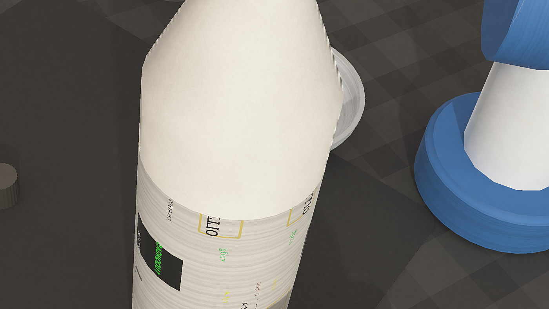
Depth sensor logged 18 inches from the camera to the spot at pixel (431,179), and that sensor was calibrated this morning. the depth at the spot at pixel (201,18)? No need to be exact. It's 10 inches away.
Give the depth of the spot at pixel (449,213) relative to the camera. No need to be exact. The camera is 18 inches from the spot at pixel (449,213).
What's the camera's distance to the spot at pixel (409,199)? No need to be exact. Depth: 19 inches.
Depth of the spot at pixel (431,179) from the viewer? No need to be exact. The depth is 18 inches.
